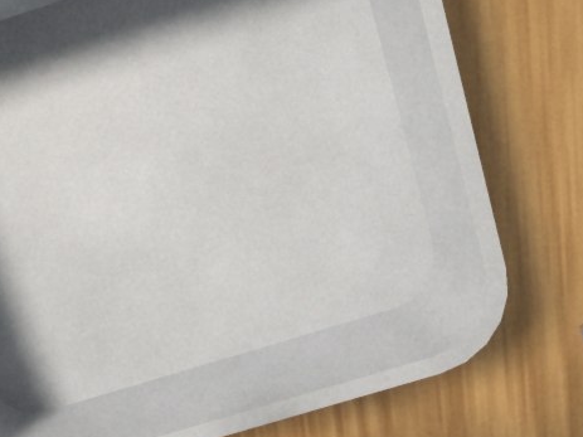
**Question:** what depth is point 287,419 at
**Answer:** 220mm.

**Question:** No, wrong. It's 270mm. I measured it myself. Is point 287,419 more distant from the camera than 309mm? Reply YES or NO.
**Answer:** NO.

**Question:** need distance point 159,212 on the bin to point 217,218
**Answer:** 30mm.

